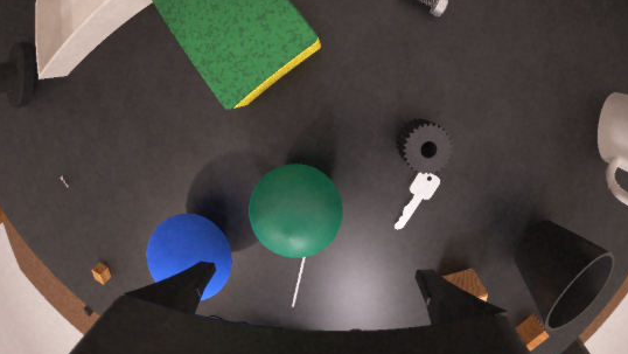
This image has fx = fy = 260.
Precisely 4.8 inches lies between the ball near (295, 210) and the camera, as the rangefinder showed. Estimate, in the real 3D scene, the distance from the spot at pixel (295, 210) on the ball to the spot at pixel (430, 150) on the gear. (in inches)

3.4

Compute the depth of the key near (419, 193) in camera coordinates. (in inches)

6.4

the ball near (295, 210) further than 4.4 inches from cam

yes

